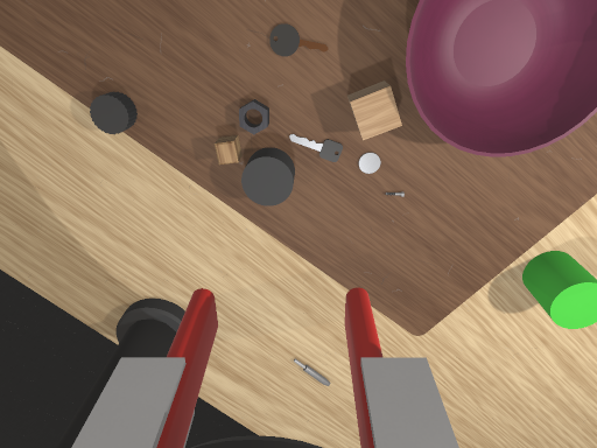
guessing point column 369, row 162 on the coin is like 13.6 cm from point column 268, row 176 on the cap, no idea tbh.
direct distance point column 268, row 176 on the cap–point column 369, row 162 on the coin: 9.8 cm.
